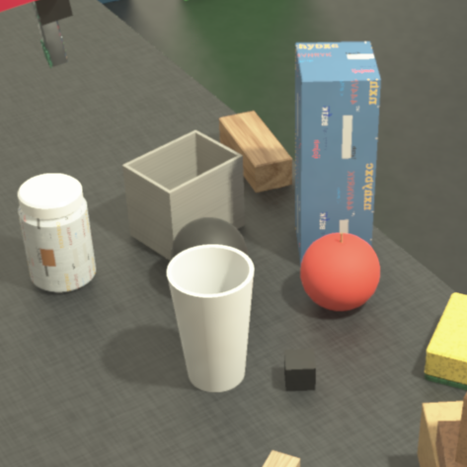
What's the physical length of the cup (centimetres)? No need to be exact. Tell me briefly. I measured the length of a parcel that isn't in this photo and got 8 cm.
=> The span of the cup along its longest direction is 12 cm.
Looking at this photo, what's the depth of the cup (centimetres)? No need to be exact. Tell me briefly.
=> The cup sits 89 cm from the camera.
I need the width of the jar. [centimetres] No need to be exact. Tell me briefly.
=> Edge to edge, the jar spans 6 cm.
